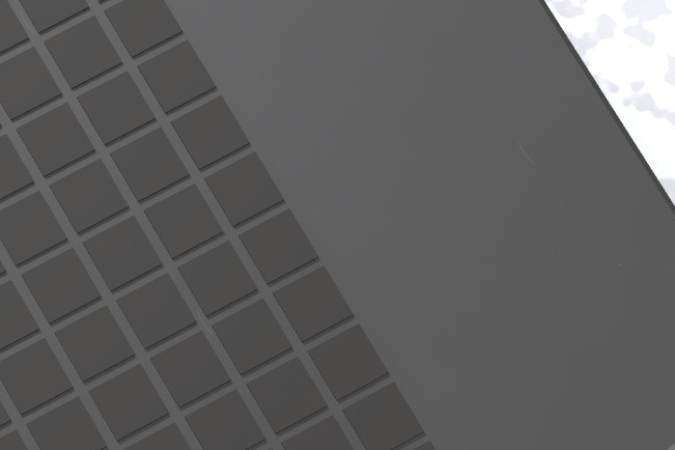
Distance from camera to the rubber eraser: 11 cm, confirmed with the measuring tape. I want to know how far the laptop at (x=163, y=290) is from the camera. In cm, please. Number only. 118.3
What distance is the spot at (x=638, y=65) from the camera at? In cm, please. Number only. 122.3
